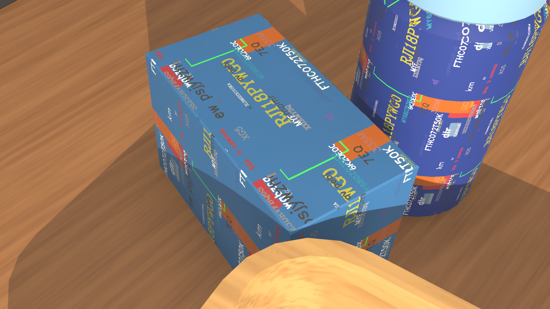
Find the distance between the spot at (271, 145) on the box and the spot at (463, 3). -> 3.7 inches
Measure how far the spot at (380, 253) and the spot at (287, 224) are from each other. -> 3.2 inches
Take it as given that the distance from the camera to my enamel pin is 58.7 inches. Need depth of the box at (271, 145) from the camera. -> 10.3 inches
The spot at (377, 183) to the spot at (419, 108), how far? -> 2 inches
